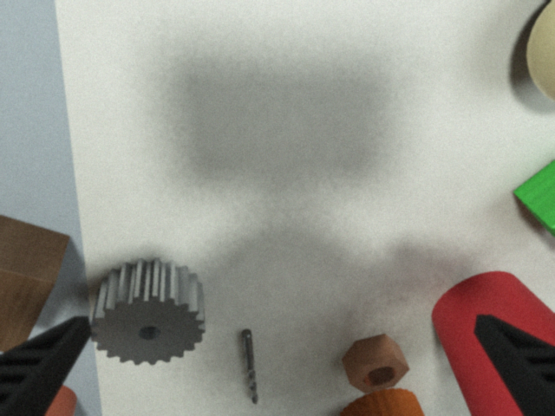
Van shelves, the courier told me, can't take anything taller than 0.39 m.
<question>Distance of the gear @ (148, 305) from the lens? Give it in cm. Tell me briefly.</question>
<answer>The scene depth at the gear @ (148, 305) is 17.3 cm.</answer>
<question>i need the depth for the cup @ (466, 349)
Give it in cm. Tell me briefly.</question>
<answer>Measured from the camera, the cup @ (466, 349) is 21.5 cm away.</answer>
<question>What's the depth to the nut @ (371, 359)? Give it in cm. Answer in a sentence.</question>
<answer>Relative to the camera, the nut @ (371, 359) sits at a depth of 24.3 cm.</answer>
